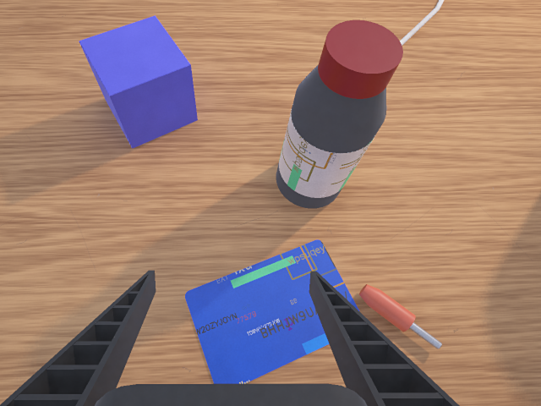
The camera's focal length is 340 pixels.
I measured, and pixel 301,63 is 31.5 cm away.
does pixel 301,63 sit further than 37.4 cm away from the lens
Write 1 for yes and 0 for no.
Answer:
0
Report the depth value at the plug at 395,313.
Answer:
Depth: 21.1 cm.
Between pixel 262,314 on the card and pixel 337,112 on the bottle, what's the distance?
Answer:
12.7 cm
